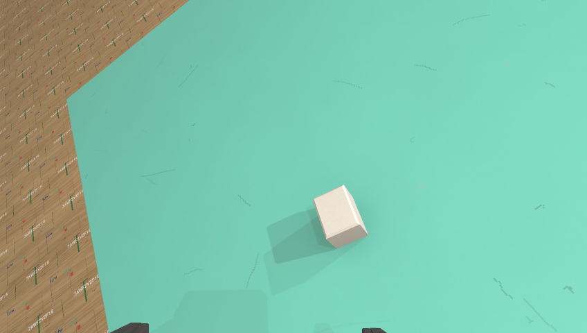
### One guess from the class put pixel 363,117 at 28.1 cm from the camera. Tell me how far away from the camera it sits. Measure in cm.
23.2 cm

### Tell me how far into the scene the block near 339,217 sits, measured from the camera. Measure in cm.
18.8 cm

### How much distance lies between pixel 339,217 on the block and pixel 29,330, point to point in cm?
173.9 cm

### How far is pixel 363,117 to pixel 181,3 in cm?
217.5 cm

